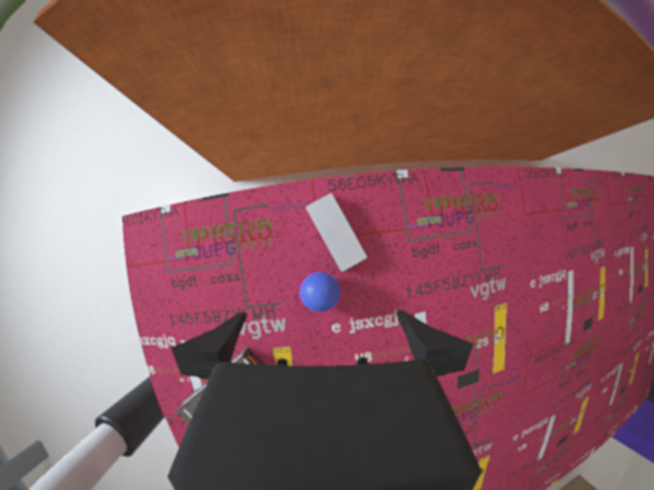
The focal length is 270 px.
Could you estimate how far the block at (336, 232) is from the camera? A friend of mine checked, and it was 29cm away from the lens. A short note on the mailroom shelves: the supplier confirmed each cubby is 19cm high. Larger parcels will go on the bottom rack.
The depth is 29cm.
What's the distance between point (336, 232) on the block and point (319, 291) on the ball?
Straight line: 7cm.
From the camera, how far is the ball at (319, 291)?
The depth is 26cm.
